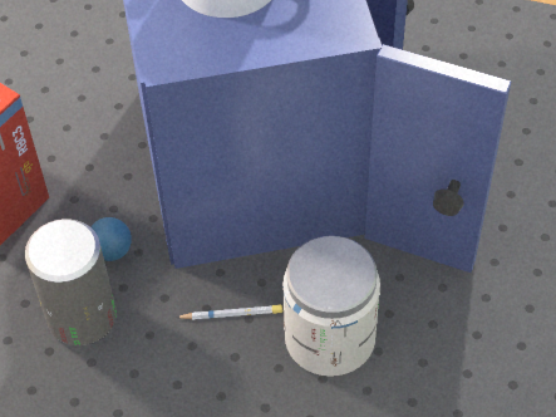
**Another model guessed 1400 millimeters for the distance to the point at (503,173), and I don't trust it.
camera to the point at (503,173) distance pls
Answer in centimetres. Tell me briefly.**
The camera is separated from the point at (503,173) by 130.7 cm.

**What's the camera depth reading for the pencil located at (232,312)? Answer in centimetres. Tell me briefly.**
The distance from the camera to the pencil located at (232,312) is 121.1 cm.

